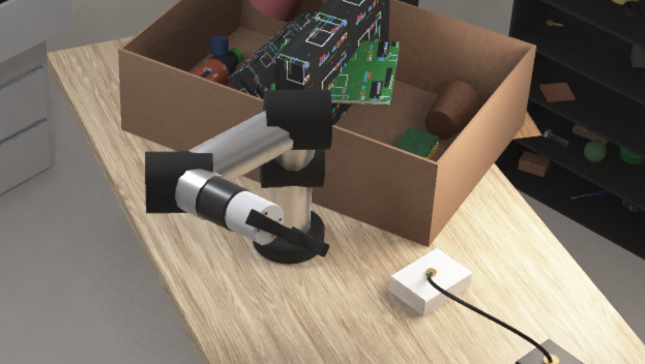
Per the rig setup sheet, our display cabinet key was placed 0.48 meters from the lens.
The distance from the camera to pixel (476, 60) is 2.79 meters.
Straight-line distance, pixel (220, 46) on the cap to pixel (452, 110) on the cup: 0.45 meters.
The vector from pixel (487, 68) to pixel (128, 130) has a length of 0.64 meters.
